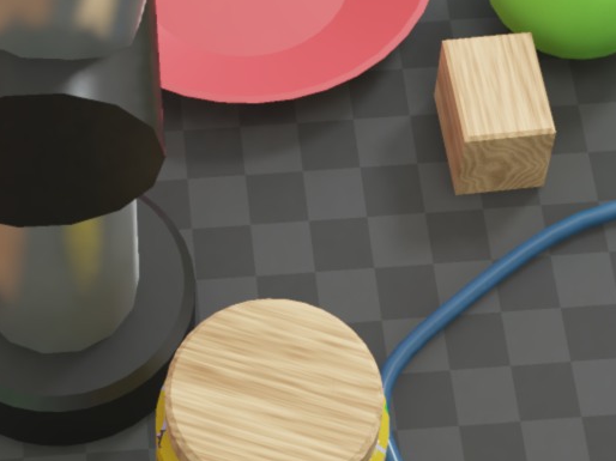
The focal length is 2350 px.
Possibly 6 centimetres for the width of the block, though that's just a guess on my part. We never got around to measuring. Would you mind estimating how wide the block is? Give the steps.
Distance ~ 88.1 cm
Endpoints: (441, 124), (547, 101)
Apparent span = sqrt((547 - 441)**2 + (124 - 101)**2) = 108 px
Real span = distance * apparent span / focal length = 88.1 * 108 / 2350 = 4.0 cm
